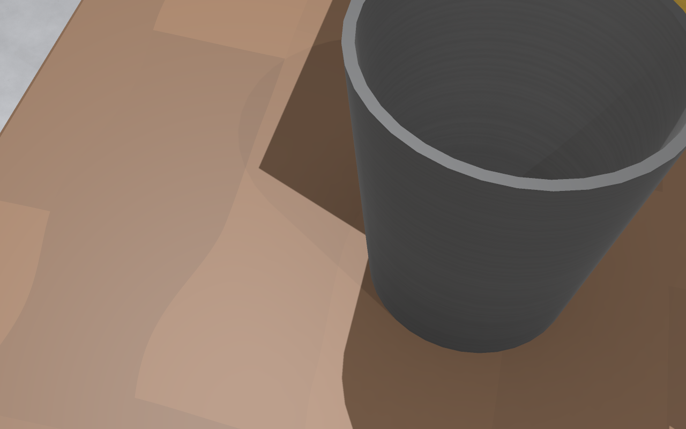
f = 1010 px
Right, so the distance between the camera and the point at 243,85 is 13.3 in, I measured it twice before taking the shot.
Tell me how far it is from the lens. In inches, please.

13.3 in, as you mentioned.

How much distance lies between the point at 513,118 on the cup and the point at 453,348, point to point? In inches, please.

2.7 in

